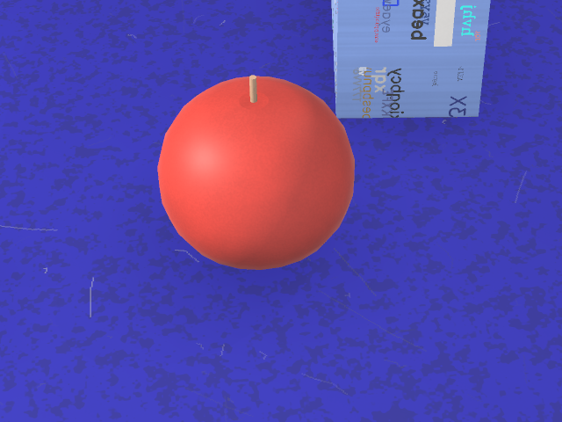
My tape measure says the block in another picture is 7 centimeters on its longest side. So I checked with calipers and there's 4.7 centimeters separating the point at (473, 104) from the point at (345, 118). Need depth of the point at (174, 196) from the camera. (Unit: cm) Around 39.9 centimeters
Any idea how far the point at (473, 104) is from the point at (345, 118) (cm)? 4.7 centimeters
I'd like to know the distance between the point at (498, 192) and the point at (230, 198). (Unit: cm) Around 11 centimeters
